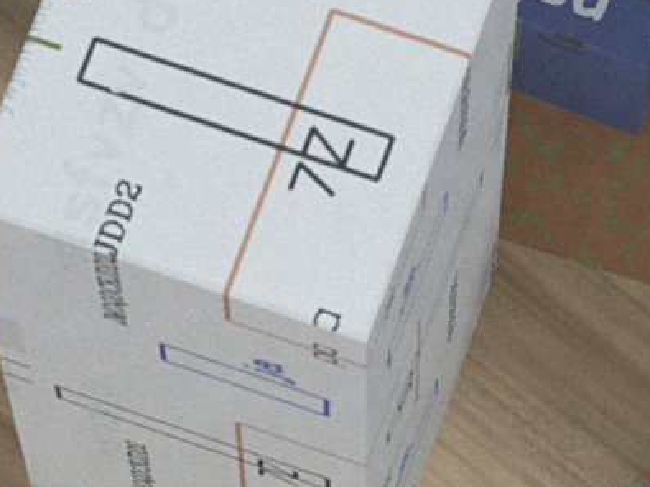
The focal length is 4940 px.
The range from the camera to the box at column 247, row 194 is 78.6 cm.
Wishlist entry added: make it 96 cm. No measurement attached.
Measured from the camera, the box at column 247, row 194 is 78.6 cm away.
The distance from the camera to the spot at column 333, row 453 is 85.1 cm.
